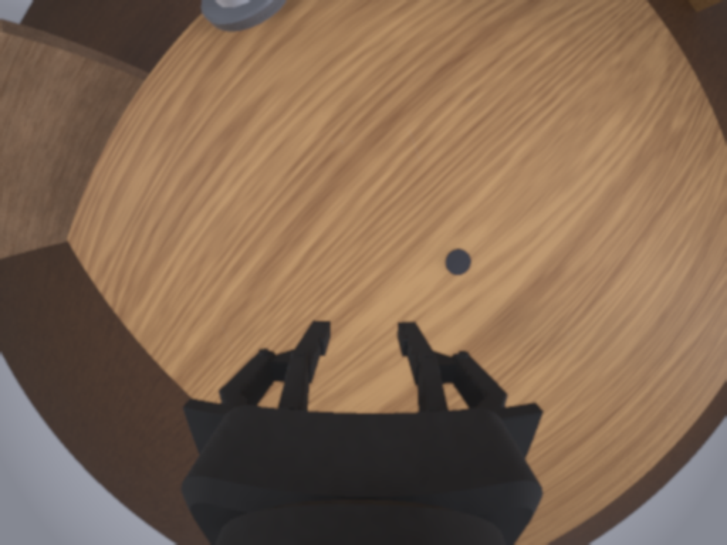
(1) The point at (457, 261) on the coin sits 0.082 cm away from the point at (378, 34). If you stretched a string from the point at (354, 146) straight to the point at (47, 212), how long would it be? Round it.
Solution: The distance is about 135 cm.
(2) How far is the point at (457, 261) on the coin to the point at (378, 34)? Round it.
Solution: That 0.082 cm doesn't fit this picture. I'd estimate 21 cm.
